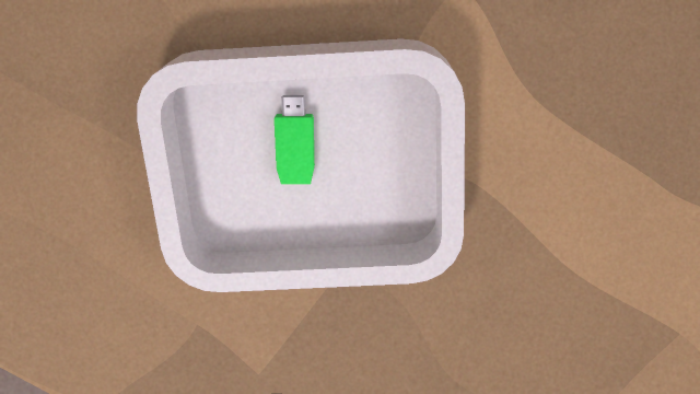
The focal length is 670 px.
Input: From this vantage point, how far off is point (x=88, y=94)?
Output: 241 millimeters
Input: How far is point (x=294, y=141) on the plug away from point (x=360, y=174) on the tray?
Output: 28 millimeters
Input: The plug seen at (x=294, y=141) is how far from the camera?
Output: 238 millimeters
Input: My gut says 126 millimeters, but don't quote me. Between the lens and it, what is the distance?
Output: 238 millimeters
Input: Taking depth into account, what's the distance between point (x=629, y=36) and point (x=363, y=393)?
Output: 177 millimeters
